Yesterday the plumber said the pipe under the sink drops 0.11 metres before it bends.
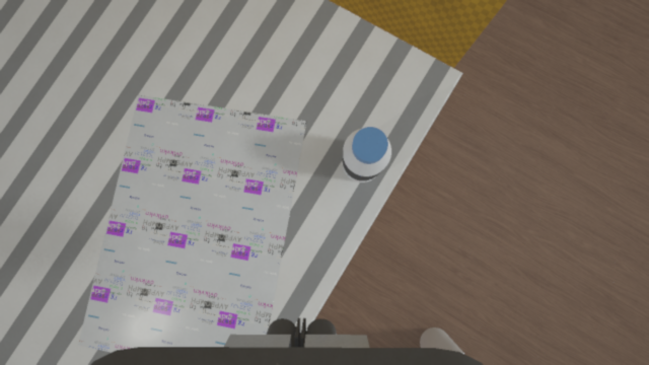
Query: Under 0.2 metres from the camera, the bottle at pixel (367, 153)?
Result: no
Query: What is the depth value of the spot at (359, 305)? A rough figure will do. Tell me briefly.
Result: It's about 0.95 metres away.
